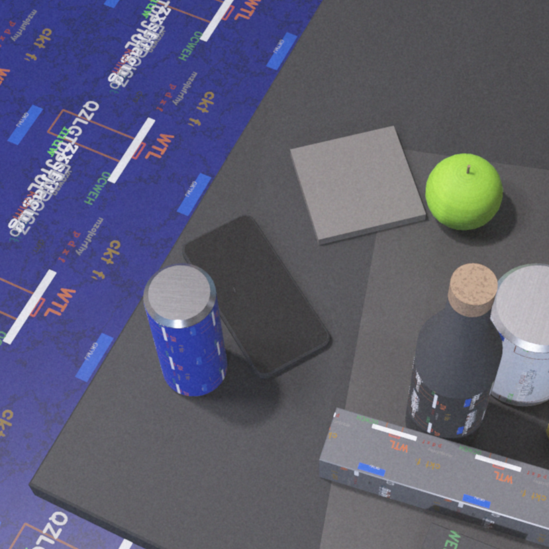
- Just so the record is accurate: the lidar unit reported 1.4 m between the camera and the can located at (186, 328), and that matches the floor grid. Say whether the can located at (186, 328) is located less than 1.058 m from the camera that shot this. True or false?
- False.
